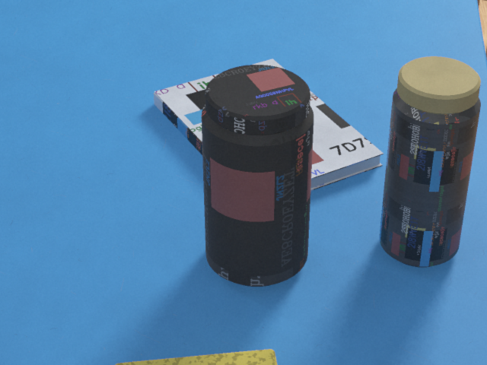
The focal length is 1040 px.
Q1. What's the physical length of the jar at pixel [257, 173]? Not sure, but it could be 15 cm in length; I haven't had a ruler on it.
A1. 16 cm

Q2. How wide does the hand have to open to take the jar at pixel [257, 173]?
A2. 7 cm

